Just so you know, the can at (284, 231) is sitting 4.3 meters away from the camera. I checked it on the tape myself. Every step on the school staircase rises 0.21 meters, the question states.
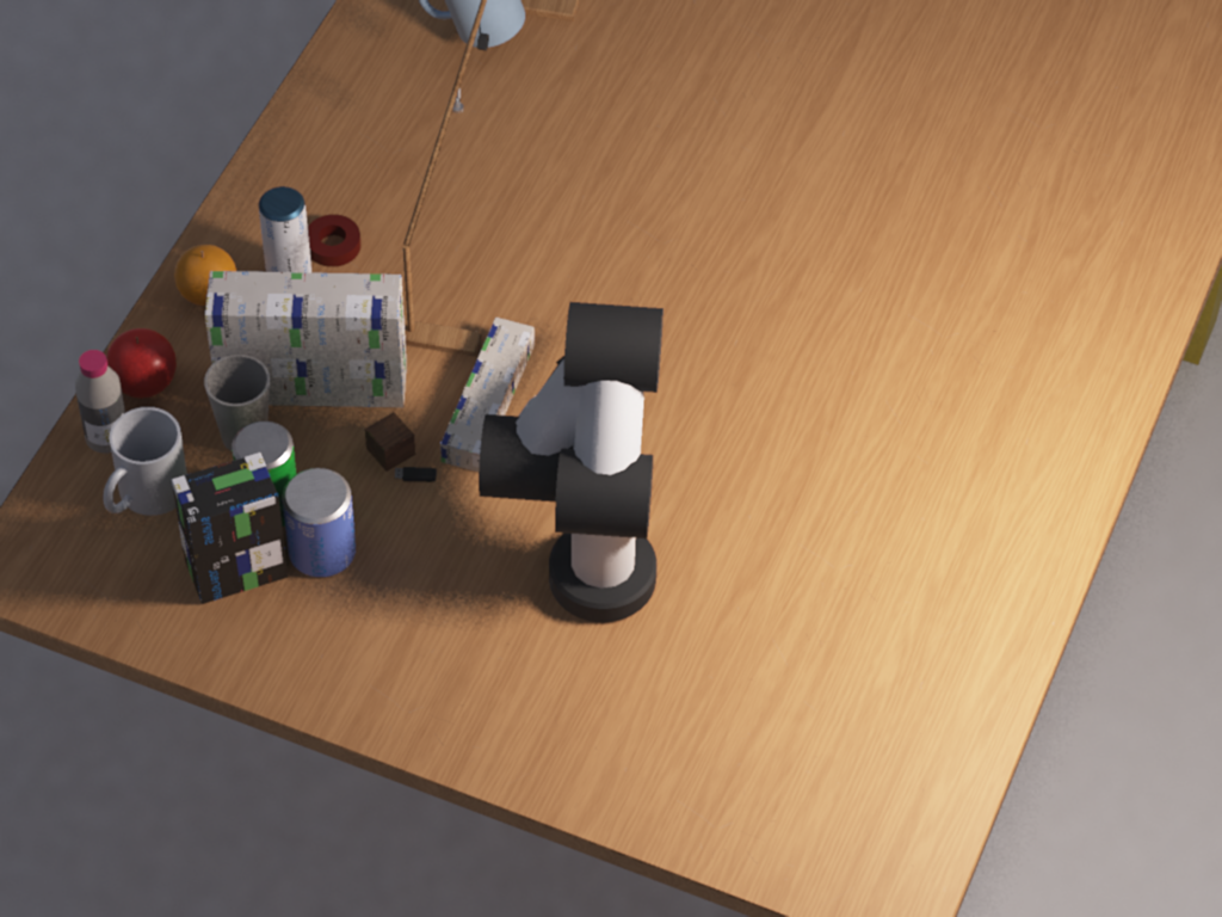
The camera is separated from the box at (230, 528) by 4 meters.
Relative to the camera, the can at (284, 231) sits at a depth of 4.3 meters.
